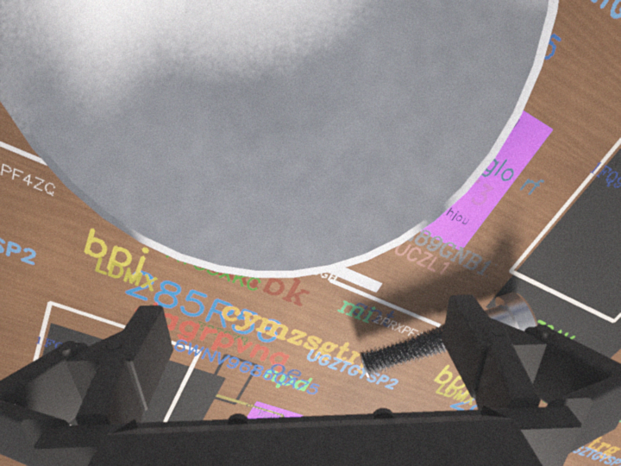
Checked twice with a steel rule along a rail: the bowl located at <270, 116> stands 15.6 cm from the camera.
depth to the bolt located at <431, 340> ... 20.2 cm
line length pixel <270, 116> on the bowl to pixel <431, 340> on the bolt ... 15.1 cm
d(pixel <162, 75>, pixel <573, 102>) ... 18.5 cm
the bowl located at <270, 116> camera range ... 15.6 cm
